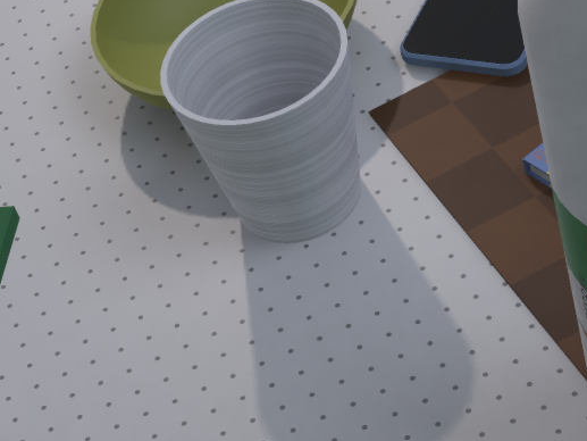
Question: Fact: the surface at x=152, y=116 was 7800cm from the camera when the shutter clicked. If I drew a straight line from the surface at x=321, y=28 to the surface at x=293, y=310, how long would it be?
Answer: 13.4cm

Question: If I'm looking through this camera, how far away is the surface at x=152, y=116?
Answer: It looks closer to 98.9cm, so I'd double-check that 7800cm.

